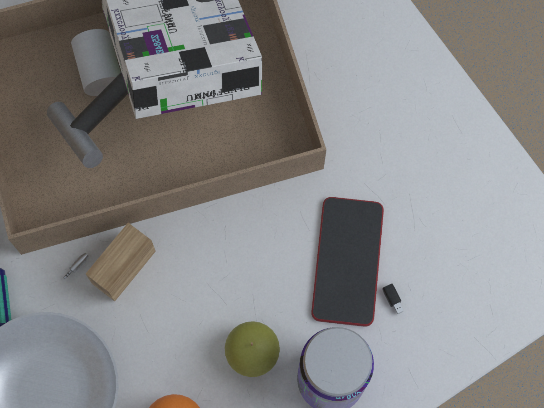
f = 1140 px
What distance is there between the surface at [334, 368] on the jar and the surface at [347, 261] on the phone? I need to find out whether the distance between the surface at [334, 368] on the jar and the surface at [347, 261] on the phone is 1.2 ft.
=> Approximately 0.7 ft.
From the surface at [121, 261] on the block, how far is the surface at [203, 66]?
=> Just about 0.9 ft.
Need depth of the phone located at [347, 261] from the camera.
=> It's about 4.7 ft away.
